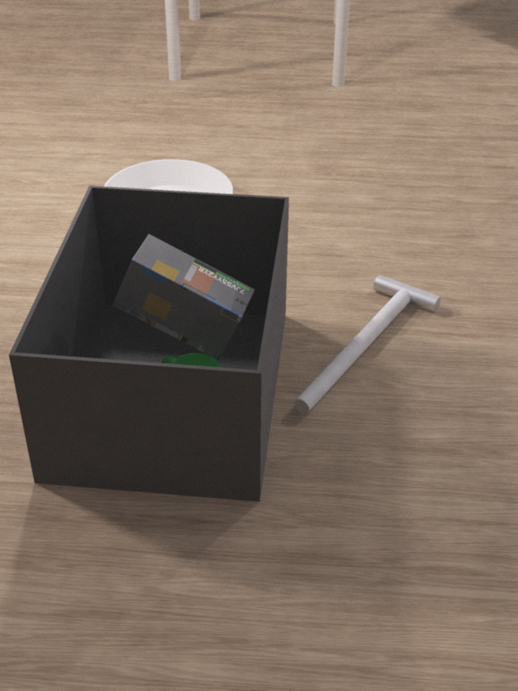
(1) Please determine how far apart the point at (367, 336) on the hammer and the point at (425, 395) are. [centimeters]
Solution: about 13.5 cm
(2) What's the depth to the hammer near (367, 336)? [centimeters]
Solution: about 150.5 cm
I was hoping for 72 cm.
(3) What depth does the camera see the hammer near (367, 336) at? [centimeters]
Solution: about 150.5 cm
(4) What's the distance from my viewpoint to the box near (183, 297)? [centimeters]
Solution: about 131.7 cm
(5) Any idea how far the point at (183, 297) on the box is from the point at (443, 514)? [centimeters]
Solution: about 44.4 cm
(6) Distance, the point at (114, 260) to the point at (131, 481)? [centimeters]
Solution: about 41.4 cm
